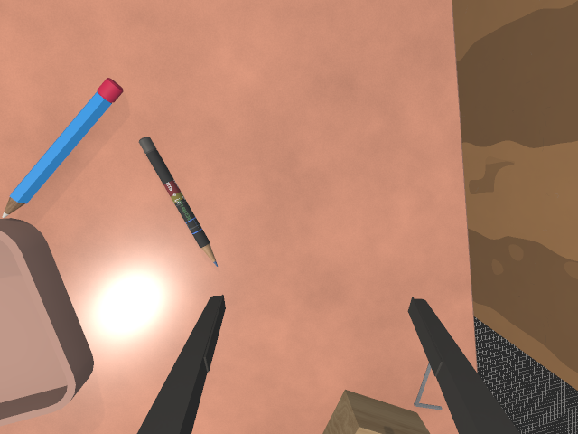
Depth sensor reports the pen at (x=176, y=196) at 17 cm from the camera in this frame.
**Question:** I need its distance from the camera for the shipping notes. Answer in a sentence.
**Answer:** The pen at (x=176, y=196) has a depth from the camera of 17 cm.

